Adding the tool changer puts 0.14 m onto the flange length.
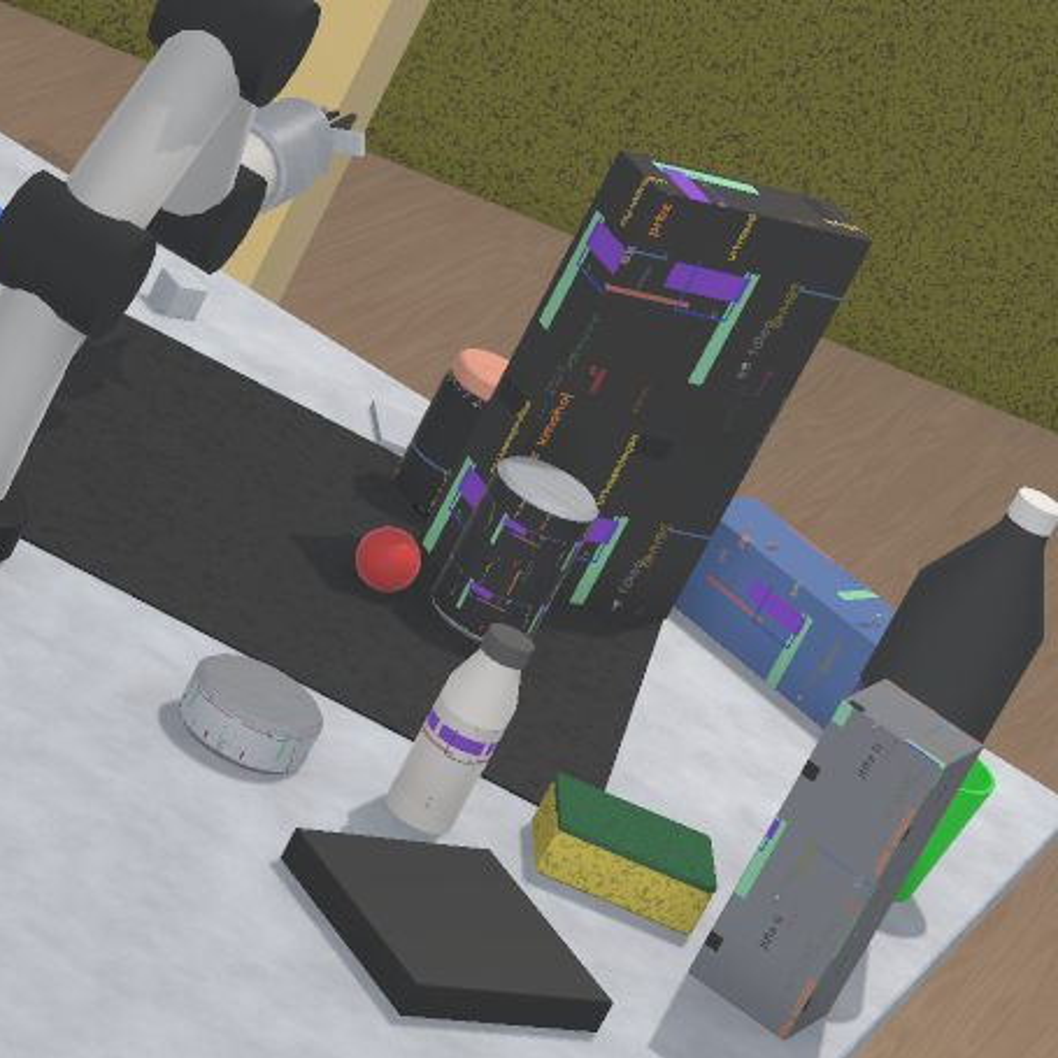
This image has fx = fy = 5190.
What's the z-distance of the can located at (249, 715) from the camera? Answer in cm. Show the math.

Real span ≈ 8.3 cm
Edges: (189, 684), (312, 745)
Span in pixels = √((312 − 189)² + (745 − 684)²) = 137 px
Distance from the camera = focal length × real span ÷ span in pixels = 5190 × 8.3 ÷ 137 = 314.4 cm
